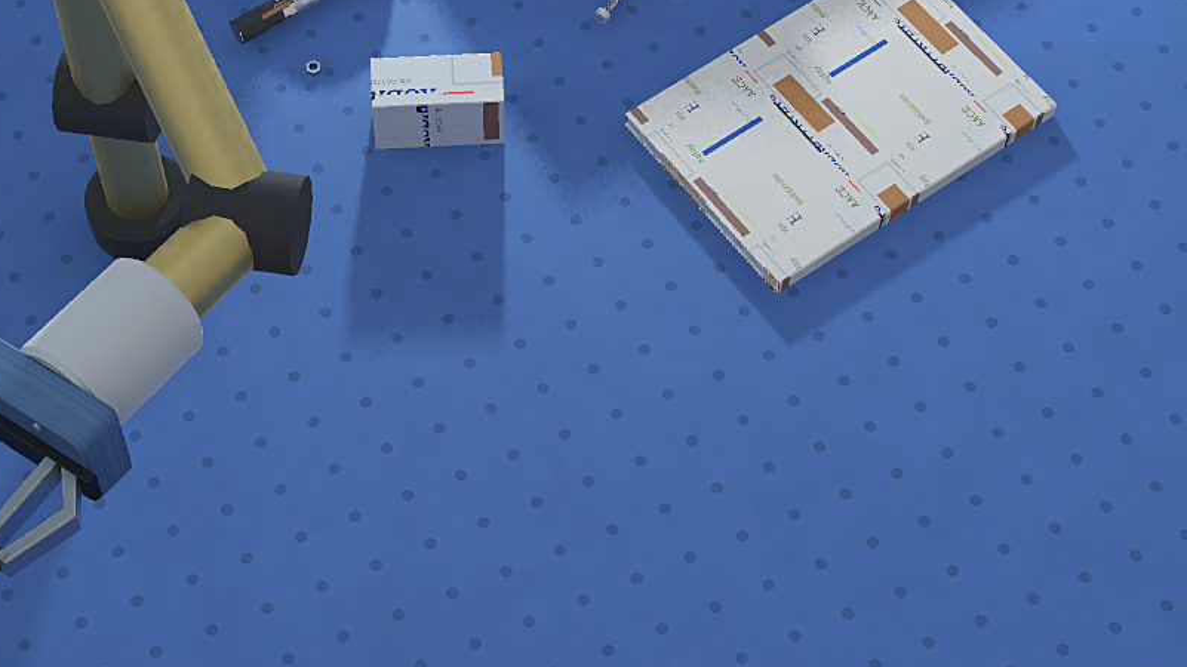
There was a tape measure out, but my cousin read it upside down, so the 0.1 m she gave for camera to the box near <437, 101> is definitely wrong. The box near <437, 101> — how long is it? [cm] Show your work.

Depth ≈ 159.6 cm
Endpoints: (372, 103), (503, 97)
Size in the image = √((503 - 372)² + (103 - 97)²) = 131 px
Focal length ≈ 2380 px
Real size = depth × size in the image / focal length = 159.6 × 131 / 2380 = 8.8 cm
